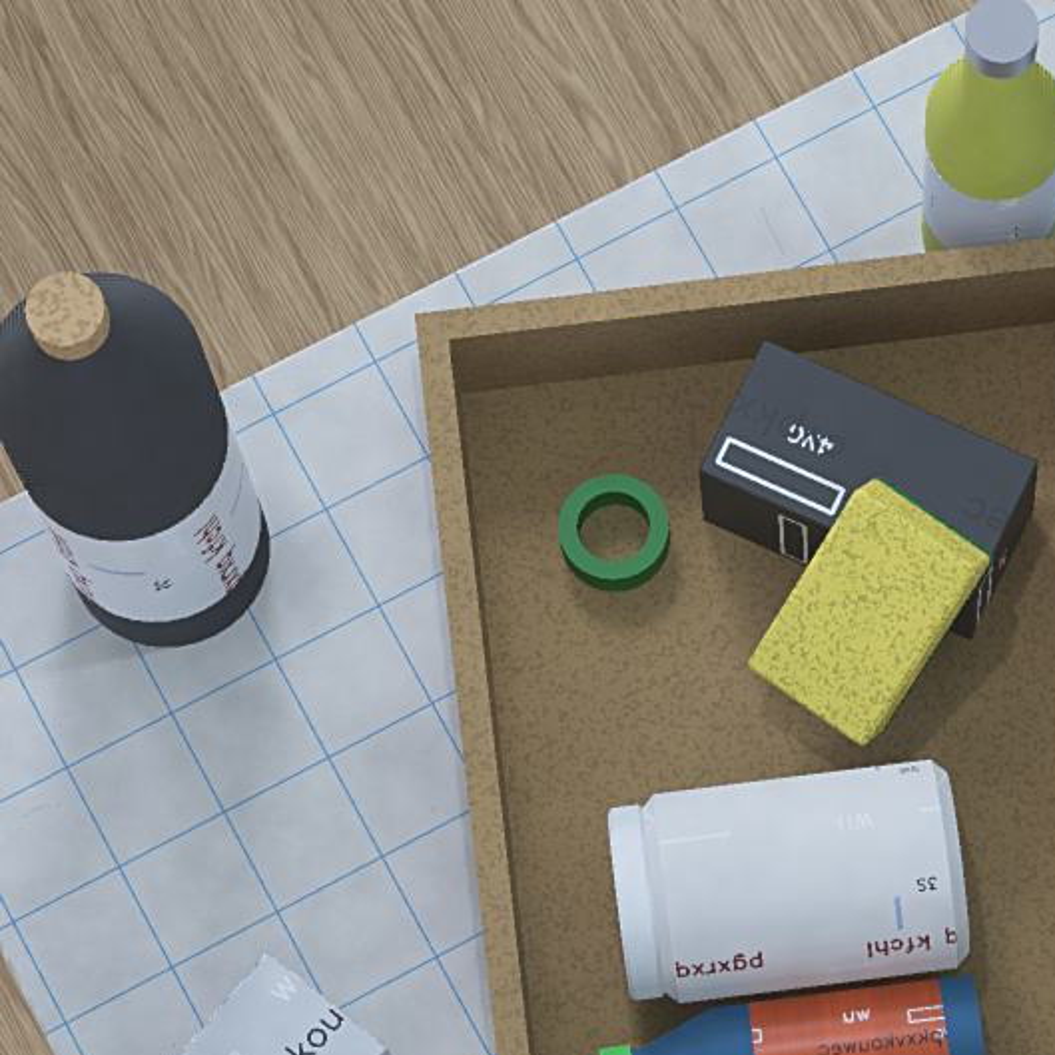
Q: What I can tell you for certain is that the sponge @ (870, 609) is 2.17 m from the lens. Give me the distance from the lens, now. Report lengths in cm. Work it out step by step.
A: Distance from the camera = 217.0 cm (your figure)
There's nothing to calculate: the depth is 217.0 cm.
